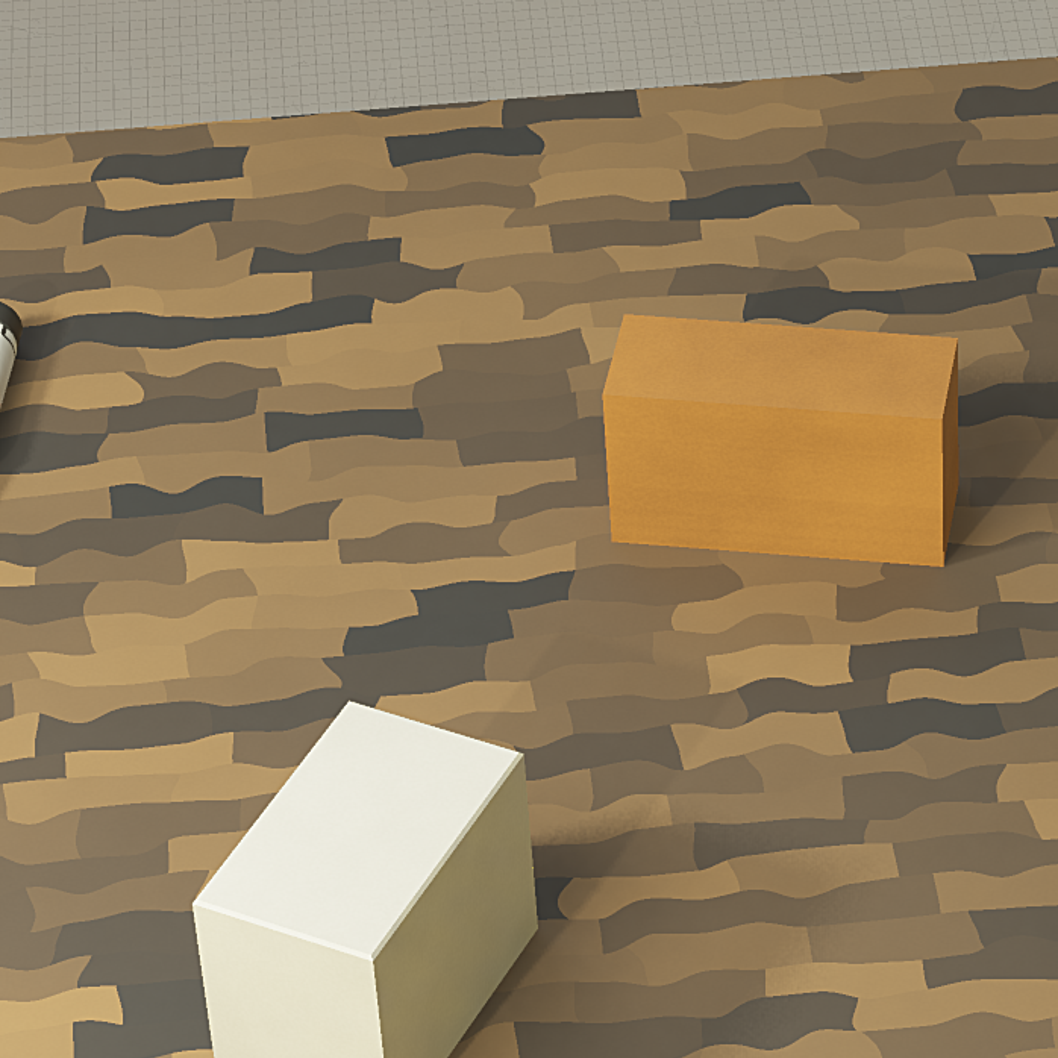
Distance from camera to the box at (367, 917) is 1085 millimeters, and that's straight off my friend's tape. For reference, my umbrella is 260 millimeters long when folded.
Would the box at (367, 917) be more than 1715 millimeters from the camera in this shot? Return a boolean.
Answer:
False
